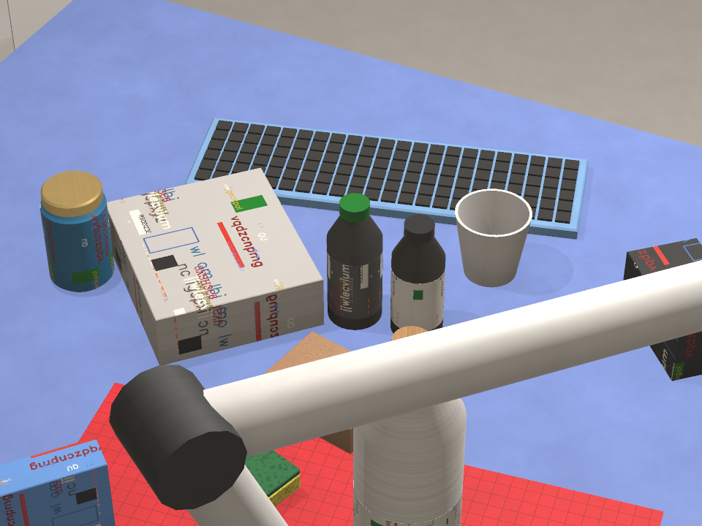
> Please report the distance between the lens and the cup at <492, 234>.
73.8 in or so.
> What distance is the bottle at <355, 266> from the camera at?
I'd say 68.7 in.
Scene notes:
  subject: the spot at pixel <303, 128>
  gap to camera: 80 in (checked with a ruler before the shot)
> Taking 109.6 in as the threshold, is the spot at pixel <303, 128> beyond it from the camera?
No
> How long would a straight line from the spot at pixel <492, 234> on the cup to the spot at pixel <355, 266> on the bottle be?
It comes to 7.8 in.
